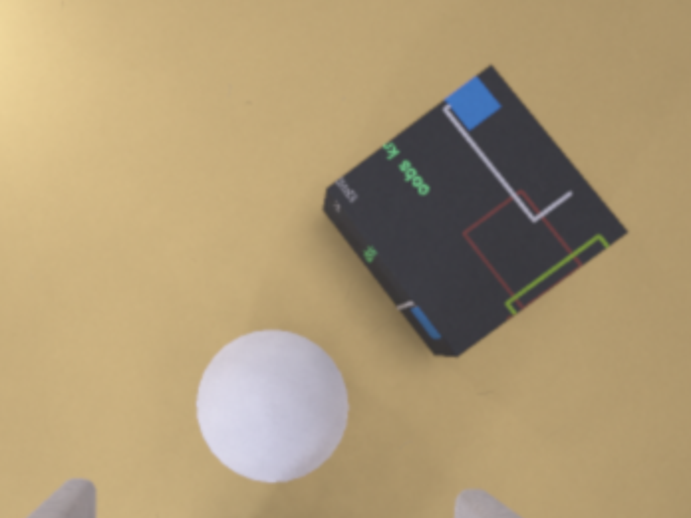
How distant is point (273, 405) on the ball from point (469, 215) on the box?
It's about 115 millimeters.

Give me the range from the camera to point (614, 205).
Point (614, 205) sits about 335 millimeters away.

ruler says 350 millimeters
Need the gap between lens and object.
350 millimeters from the camera.

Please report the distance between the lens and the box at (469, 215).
The depth is 293 millimeters.

